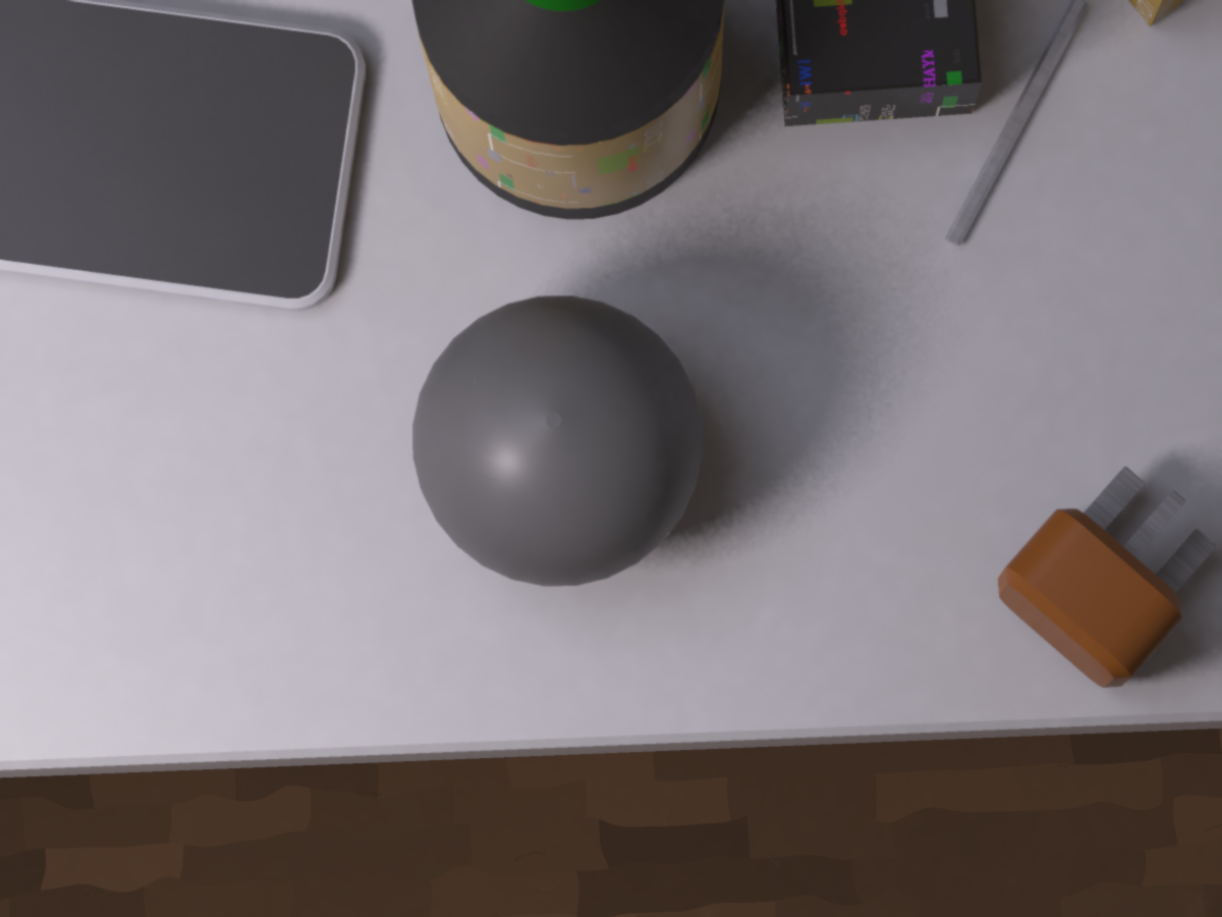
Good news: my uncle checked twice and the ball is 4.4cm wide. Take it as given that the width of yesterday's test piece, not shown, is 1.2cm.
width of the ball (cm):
4.4
